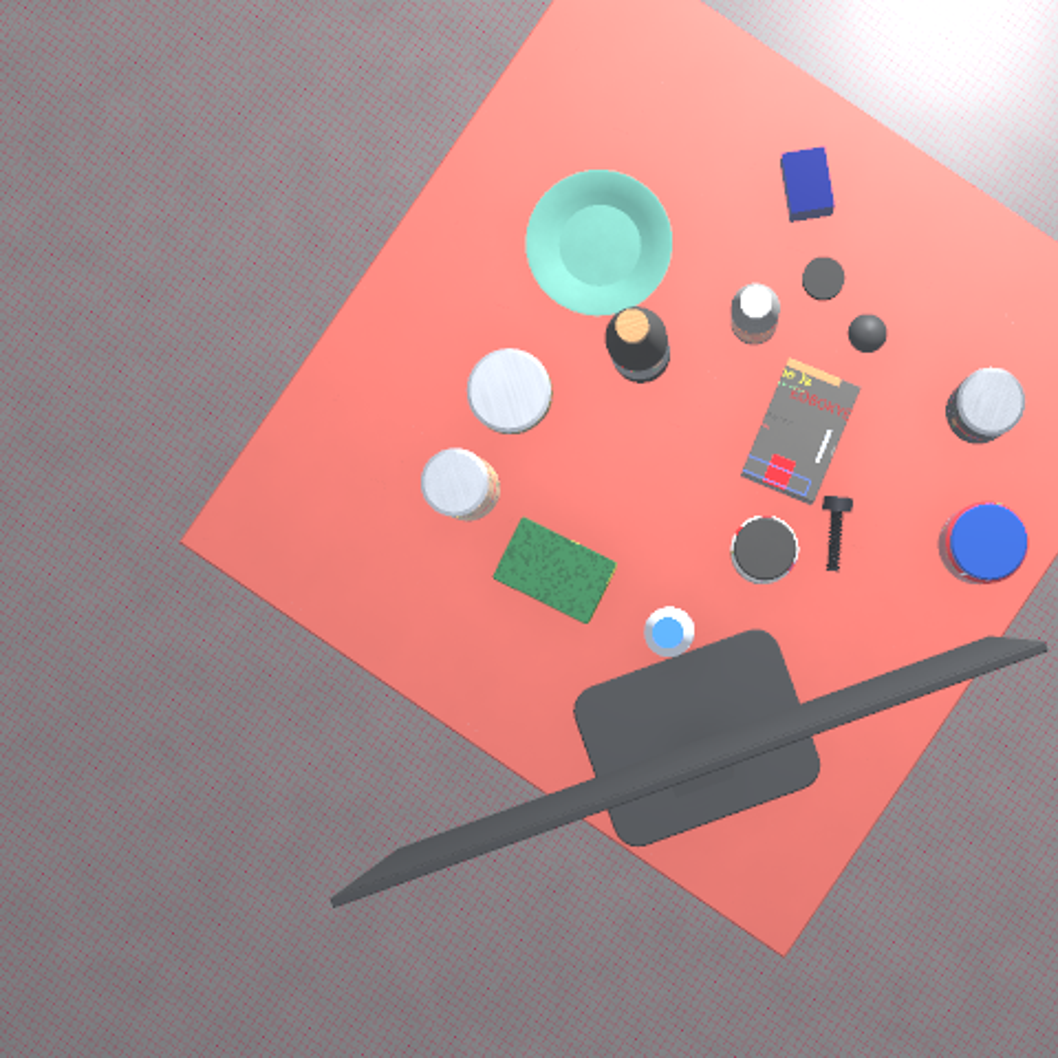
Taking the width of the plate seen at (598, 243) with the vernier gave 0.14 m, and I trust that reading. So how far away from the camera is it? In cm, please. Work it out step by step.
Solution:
Actual size = 14.0 cm, as given
Endpoints: (527, 242), (671, 242)
Size in the image = 671 - 527 = 144 px
Focal length ≈ 2230 px
Distance from the camera = focal length × actual size / size in the image = 2230 × 14.0 / 144 = 216.8 cm
